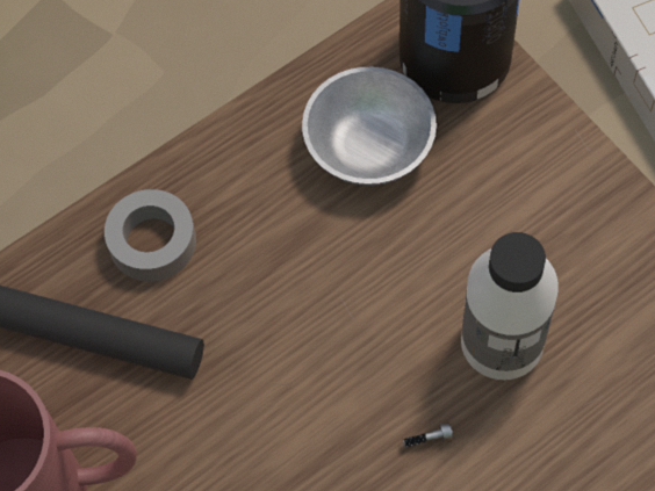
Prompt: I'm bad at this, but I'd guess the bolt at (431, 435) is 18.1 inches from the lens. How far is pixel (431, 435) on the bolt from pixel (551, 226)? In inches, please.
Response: roughly 6.3 inches

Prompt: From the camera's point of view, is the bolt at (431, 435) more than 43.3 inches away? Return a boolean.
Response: False

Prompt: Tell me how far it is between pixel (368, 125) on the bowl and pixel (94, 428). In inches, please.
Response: They're about 11.4 inches apart.

